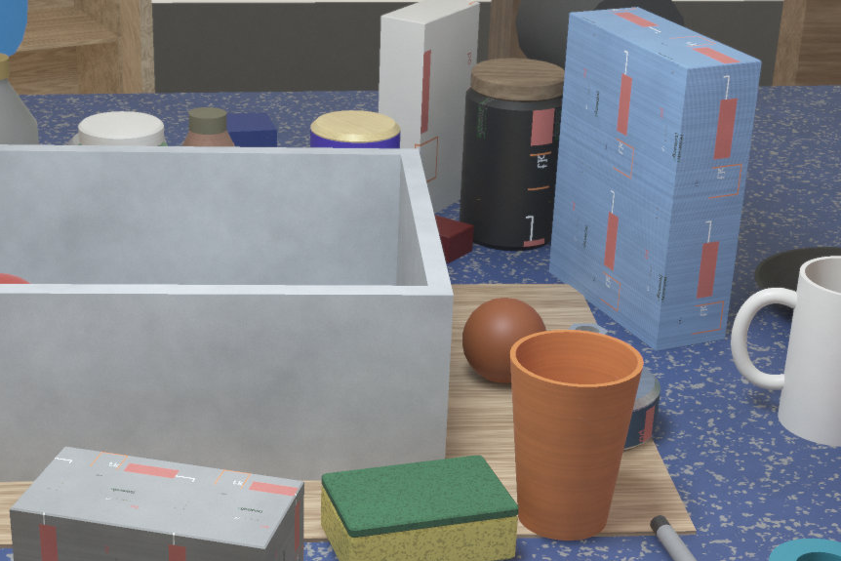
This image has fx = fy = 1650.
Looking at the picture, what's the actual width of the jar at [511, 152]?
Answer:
75 mm
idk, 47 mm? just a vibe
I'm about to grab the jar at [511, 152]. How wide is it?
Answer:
75 mm
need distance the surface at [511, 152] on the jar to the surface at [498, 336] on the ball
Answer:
262 mm
